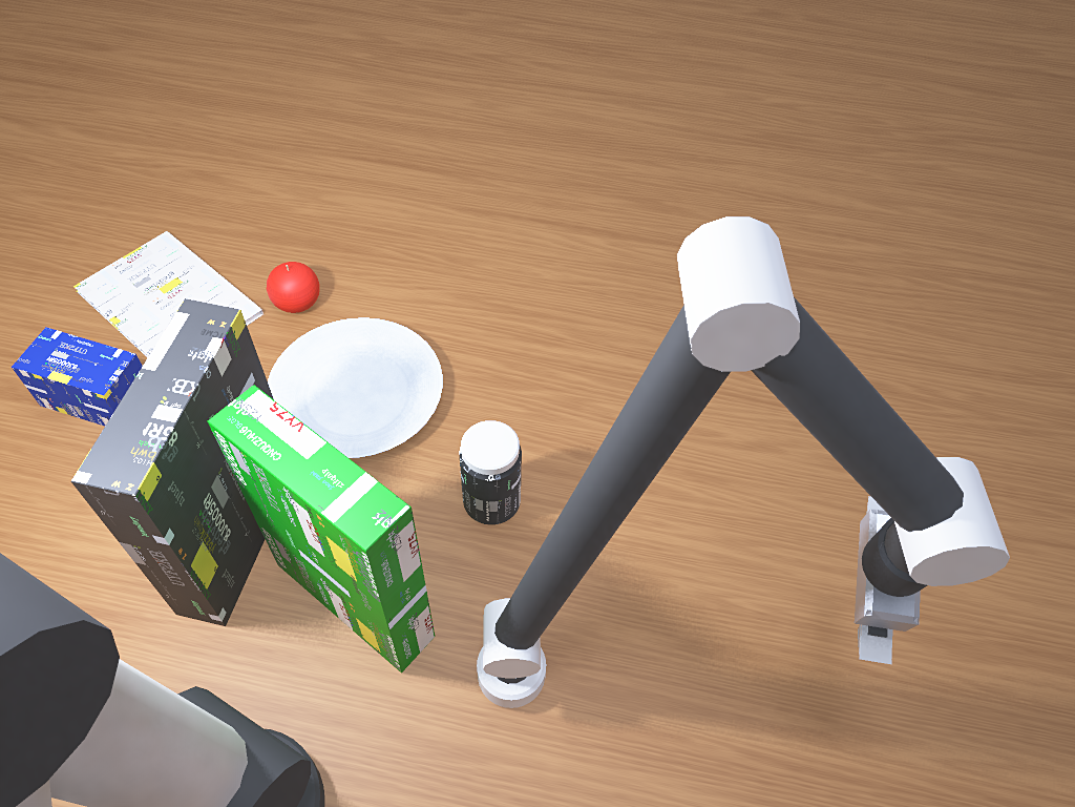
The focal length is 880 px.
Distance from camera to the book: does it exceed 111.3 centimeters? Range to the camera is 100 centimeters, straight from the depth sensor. No.
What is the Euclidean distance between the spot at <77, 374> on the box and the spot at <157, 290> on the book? Approx. 17.5 centimeters.
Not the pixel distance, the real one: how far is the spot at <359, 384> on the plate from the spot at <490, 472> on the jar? Approx. 23.9 centimeters.
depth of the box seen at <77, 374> Approx. 85.7 centimeters.
